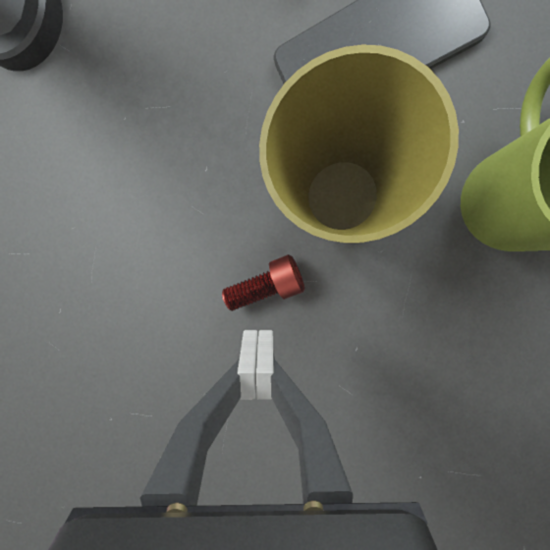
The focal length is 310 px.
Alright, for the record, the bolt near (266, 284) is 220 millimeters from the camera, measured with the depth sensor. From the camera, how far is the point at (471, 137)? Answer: 214 millimeters.
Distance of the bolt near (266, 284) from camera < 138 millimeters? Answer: No.
